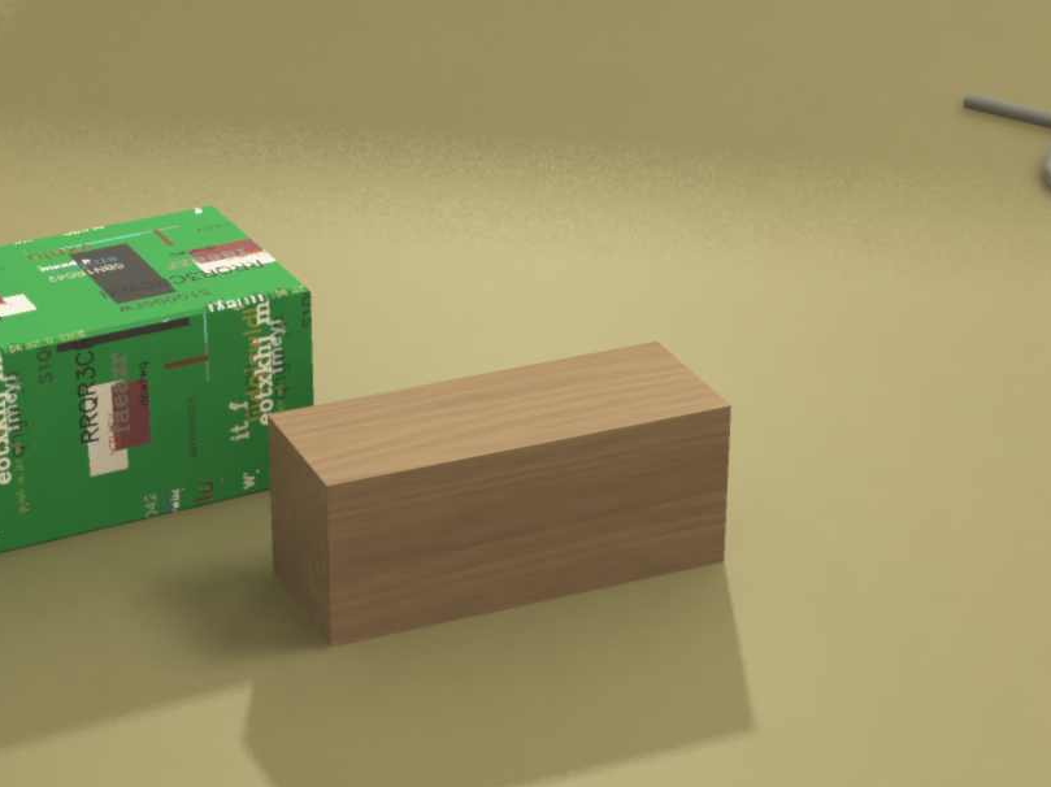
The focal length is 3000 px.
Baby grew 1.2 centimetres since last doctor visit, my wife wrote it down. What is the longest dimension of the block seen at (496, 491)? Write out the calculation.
Depth ≈ 55.0 cm
Endpoints: (272, 536), (727, 450)
Span in pixels = √((727 − 272)² + (536 − 450)²) = 463 px
Physical span = depth × span in pixels / focal length = 55.0 × 463 / 3000 = 8.5 cm
